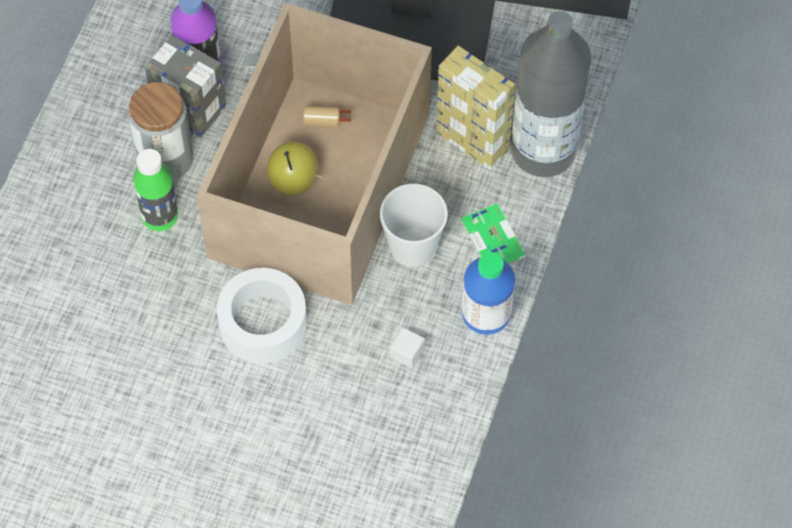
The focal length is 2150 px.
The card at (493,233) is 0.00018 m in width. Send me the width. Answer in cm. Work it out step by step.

0.00018 m can't be right, so I'll go by the picture.
Depth ≈ 279.8 cm
Edge pixels: (476, 246), (510, 228)
Size in pixels = √((510 − 476)² + (246 − 228)²) = 38 px
Real size = depth × size in pixels / focal length = 279.8 × 38 / 2150 = 4.9 cm
